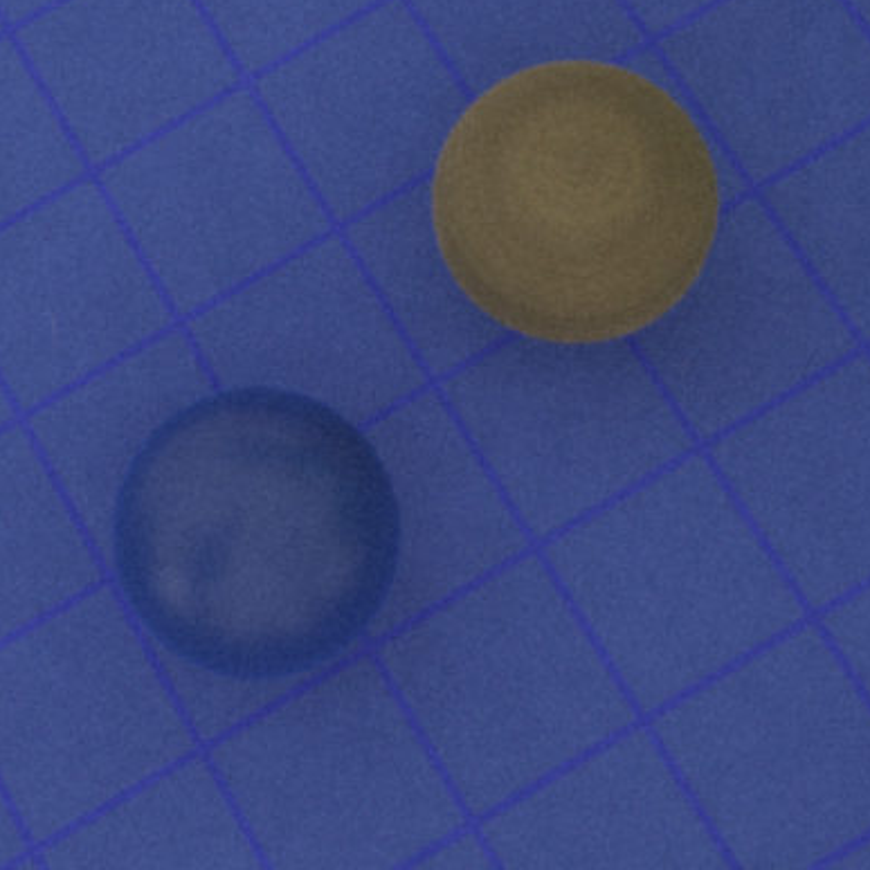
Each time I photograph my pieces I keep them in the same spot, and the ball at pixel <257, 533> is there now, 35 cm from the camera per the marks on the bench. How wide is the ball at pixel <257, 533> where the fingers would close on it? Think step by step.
Distance: about 35.0 cm (as stated)
Endpoints: (113, 533), (401, 533)
Size in the image = 401 - 113 = 288 px
Focal length: about 2010 px
True size = distance * size in the image / focal length = 35.0 * 288 / 2010 = 5.0 cm
